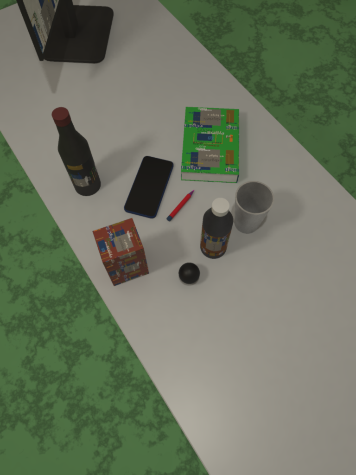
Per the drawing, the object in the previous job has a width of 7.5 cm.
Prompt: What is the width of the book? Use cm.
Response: approx. 12.7 cm

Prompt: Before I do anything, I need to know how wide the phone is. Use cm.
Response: approx. 7.4 cm

